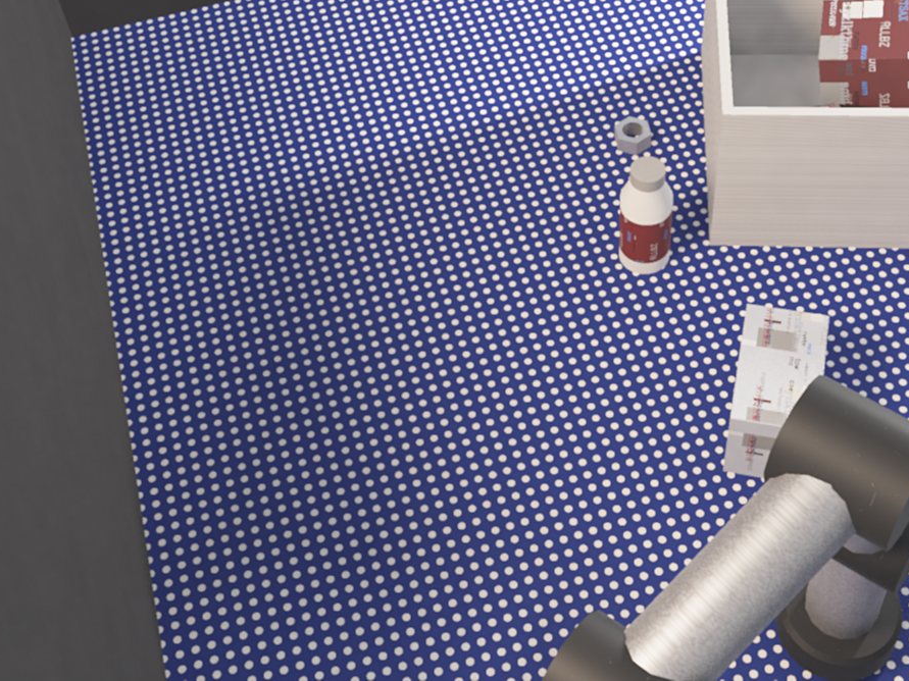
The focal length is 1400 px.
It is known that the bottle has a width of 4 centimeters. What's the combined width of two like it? 8 centimeters
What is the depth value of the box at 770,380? 99 centimeters
